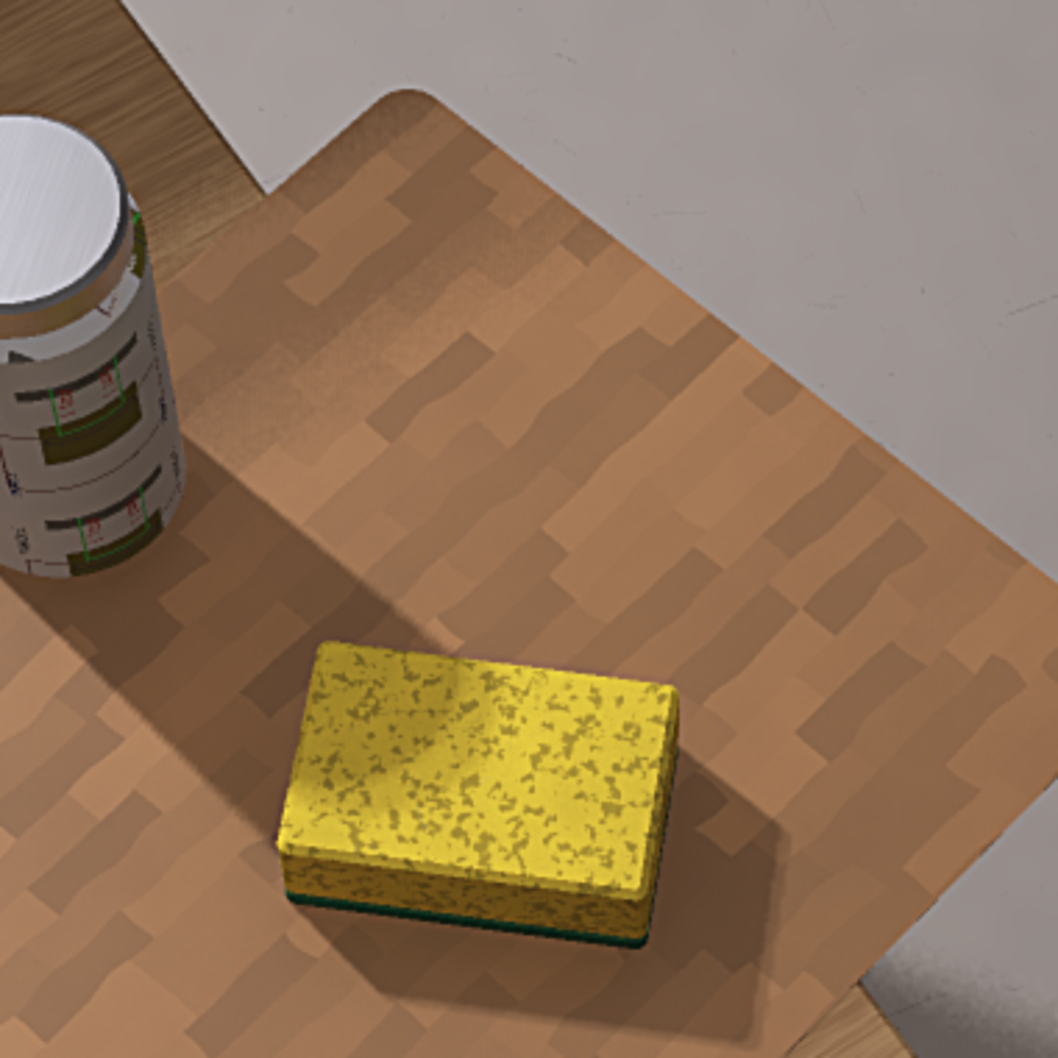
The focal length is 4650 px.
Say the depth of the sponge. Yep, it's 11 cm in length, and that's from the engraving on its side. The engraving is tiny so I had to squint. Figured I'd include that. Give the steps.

Actual span = 11.0 cm (given)
Edges: (293, 769), (666, 819)
Span in pixels = √((666 − 293)² + (819 − 769)²) = 376 px
Distance from the camera = focal length × actual span ÷ span in pixels = 4650 × 11.0 ÷ 376 = 136.0 cm
